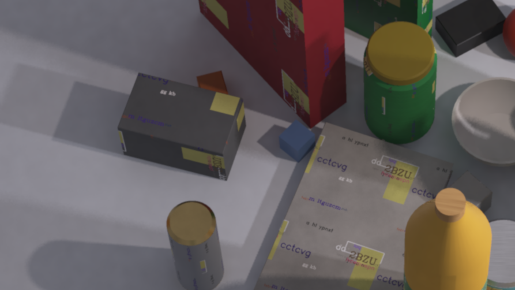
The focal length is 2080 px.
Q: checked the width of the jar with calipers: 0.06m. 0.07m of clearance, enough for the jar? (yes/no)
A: yes
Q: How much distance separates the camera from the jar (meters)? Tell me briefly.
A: The camera is 1.72m from the jar.
